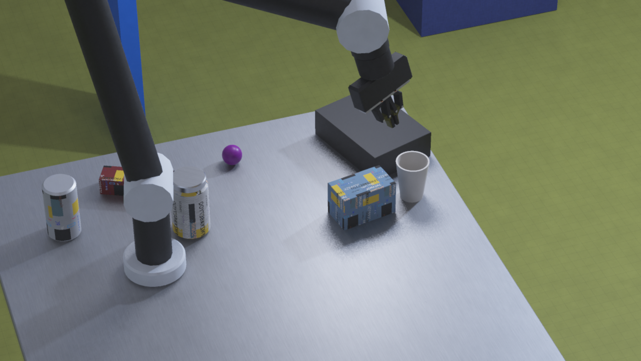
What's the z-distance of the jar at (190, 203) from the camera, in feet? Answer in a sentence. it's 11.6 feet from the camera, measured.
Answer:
Along the camera's viewing axis, the jar at (190, 203) is 11.6 feet out.
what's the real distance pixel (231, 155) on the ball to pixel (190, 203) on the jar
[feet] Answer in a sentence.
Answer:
From pixel (231, 155) on the ball to pixel (190, 203) on the jar it is 0.8 feet.
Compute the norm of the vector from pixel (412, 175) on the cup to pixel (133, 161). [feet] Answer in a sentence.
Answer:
In the real scene, pixel (412, 175) on the cup and pixel (133, 161) are separated by 2 feet, point to point.
